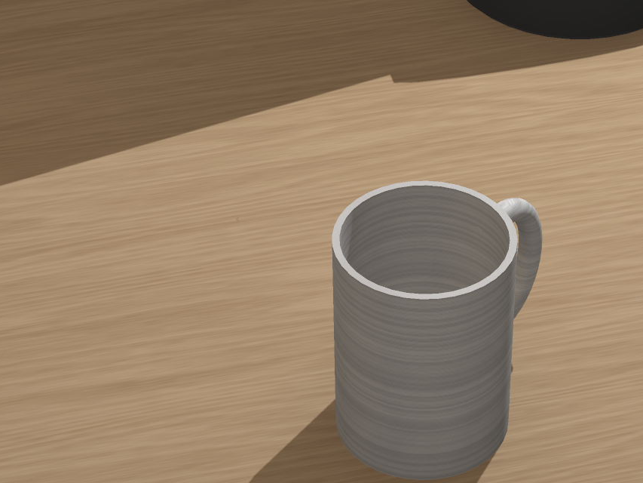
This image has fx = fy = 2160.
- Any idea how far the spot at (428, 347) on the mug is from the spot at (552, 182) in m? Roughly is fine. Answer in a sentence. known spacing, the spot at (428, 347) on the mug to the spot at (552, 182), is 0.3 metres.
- As the crow flies, the spot at (428, 347) on the mug to the spot at (552, 182) is 0.3 metres.
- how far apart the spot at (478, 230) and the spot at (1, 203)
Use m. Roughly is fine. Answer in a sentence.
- Between the spot at (478, 230) and the spot at (1, 203), the distance is 0.36 metres.
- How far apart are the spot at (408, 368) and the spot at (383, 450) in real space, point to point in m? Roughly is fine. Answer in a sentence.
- The Euclidean distance from the spot at (408, 368) to the spot at (383, 450) measures 0.07 metres.
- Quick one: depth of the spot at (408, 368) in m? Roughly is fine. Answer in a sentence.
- The camera depth at the spot at (408, 368) is 1.15 metres.
